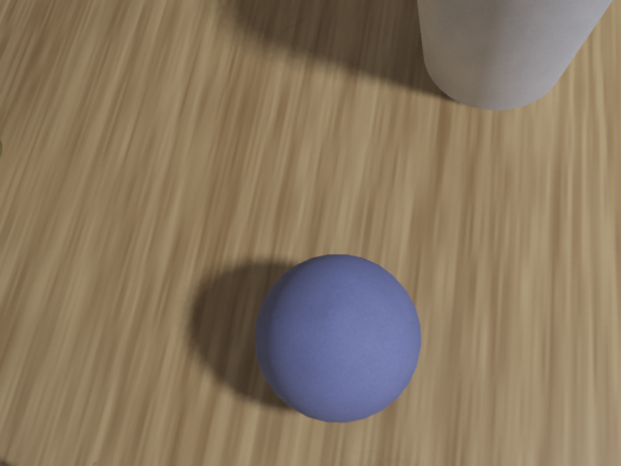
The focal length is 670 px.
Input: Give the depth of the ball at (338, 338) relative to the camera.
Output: 20.2 cm
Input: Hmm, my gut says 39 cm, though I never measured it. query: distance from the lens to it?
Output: 20.2 cm
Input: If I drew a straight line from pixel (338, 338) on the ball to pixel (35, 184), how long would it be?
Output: 17.2 cm
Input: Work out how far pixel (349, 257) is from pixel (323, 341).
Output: 3.4 cm
